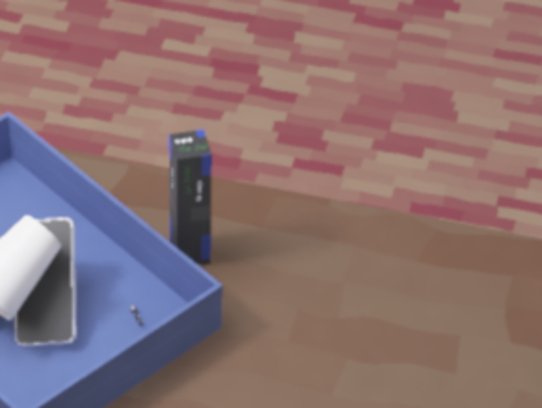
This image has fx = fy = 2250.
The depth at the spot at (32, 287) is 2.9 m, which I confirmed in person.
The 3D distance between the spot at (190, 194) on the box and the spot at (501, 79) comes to 1.92 m.
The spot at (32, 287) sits 2.9 m from the camera.
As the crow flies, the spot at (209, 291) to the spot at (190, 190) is 0.14 m.
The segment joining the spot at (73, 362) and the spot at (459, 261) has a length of 0.55 m.
